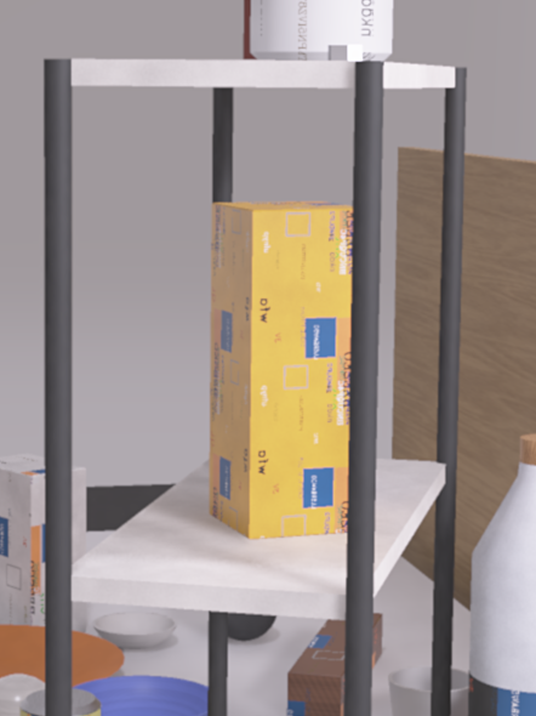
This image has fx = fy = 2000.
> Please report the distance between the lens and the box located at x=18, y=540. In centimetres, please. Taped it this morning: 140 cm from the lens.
140 cm
